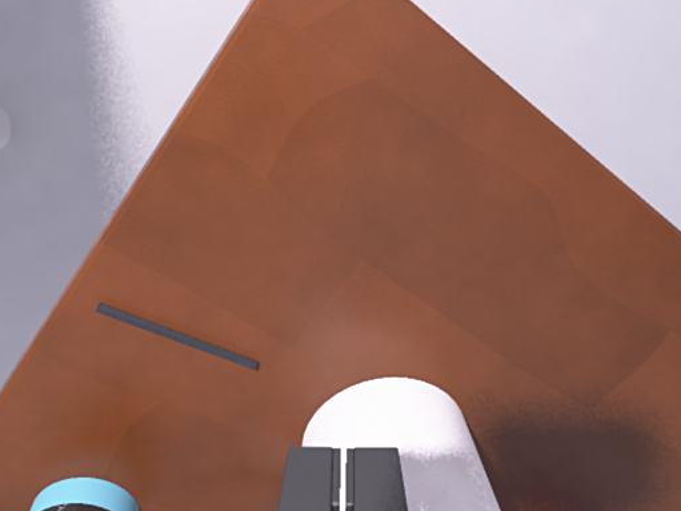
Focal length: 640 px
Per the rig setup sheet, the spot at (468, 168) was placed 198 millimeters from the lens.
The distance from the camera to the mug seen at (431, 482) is 189 millimeters.
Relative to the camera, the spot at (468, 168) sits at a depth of 198 millimeters.
